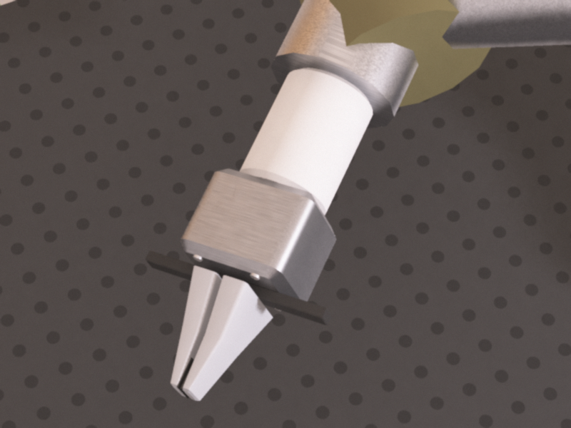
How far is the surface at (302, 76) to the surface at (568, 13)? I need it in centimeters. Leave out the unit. 14.2
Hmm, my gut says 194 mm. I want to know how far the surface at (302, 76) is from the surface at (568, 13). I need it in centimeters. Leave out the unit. 14.2
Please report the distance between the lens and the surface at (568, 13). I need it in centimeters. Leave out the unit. 79.4
